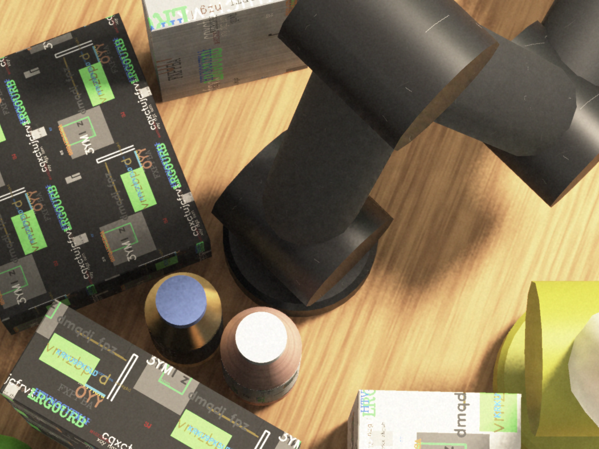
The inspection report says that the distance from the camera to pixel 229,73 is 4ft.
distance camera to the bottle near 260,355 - 3.6ft
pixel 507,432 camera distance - 3.6ft
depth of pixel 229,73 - 4ft
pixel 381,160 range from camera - 3.4ft
